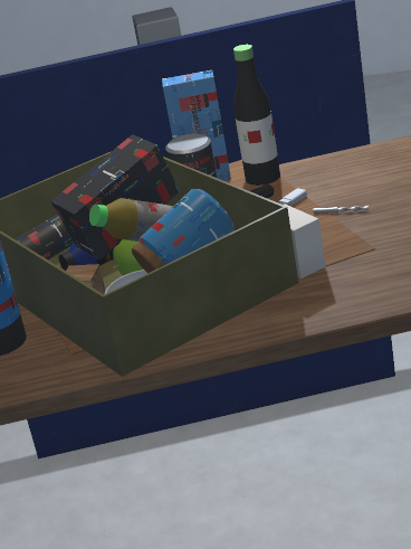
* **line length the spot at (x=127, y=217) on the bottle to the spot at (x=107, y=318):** 0.2 metres.
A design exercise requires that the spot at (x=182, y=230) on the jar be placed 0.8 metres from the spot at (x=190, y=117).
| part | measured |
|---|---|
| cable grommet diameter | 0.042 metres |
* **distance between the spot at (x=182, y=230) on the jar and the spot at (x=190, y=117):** 0.4 metres.
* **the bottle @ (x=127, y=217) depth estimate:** 1.6 metres.
